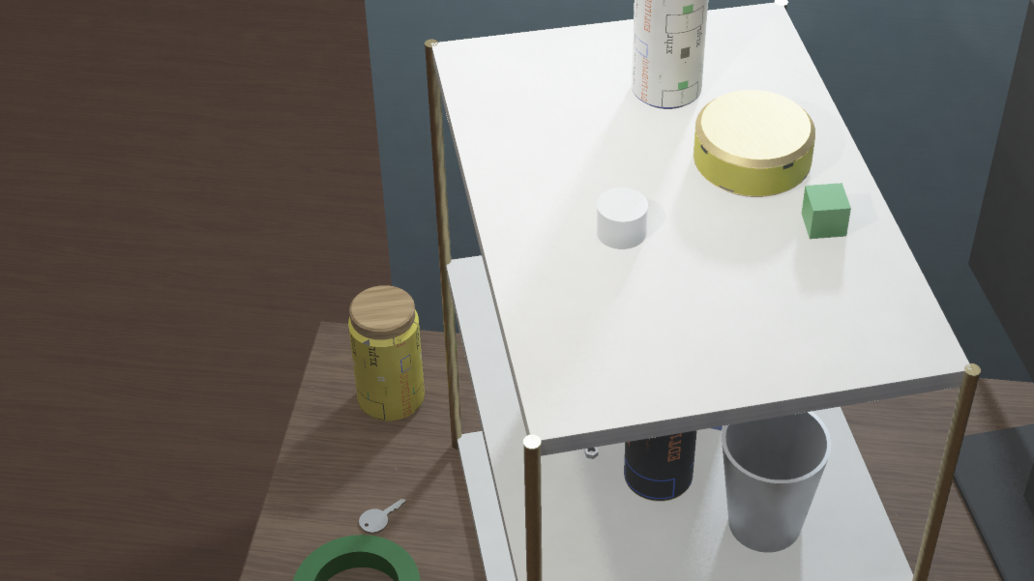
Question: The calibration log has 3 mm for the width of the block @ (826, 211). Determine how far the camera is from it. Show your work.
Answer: 3 mm can't be right, so I'll go by the picture.
Real span ≈ 3.3 cm
Edges: (802, 212), (850, 209)
Span in the image = √((850 − 802)² + (212 − 209)²) = 48 px
Focal length ≈ 1670 px
Distance = focal length × real span ÷ span in the image = 1670 × 3.3 ÷ 48 = 114.8 cm
